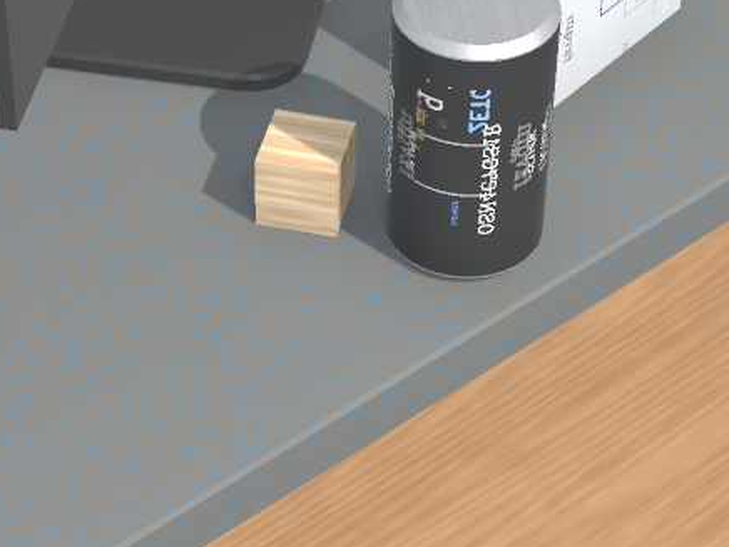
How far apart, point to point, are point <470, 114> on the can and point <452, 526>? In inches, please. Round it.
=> 42 inches
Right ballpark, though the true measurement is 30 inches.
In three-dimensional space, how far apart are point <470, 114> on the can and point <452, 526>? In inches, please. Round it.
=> 30 inches
